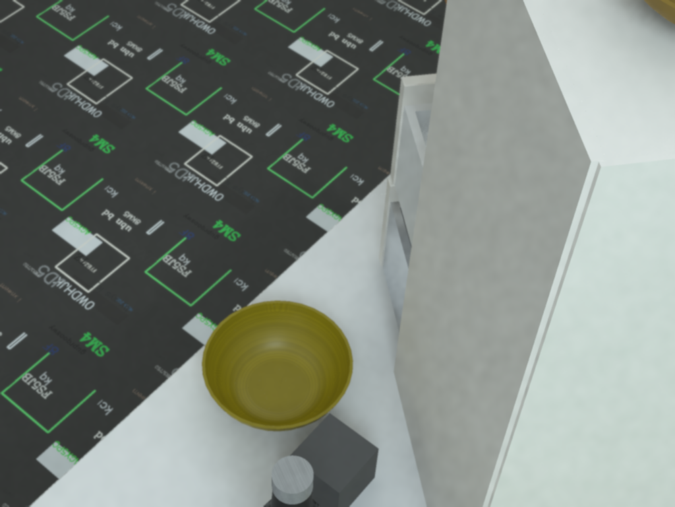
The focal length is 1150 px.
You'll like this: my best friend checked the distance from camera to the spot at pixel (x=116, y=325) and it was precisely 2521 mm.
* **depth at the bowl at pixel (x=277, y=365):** 1517 mm.
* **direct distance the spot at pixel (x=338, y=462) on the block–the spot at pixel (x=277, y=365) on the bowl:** 206 mm.
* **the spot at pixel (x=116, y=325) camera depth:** 2521 mm.
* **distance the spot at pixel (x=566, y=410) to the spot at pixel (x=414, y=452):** 483 mm.
